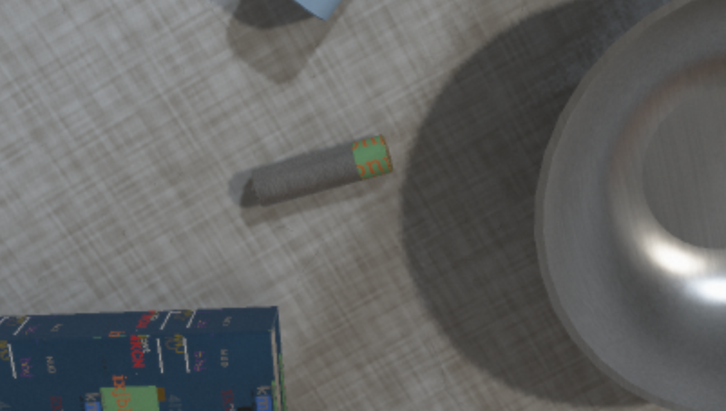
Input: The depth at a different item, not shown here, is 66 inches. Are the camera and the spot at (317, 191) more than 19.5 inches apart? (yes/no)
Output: no
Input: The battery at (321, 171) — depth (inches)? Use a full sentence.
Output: The distance between the lens and the battery at (321, 171) is 15.4 inches.
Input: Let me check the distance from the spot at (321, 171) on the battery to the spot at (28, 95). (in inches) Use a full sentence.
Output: The segment joining the spot at (321, 171) on the battery and the spot at (28, 95) has a length of 4.3 inches.
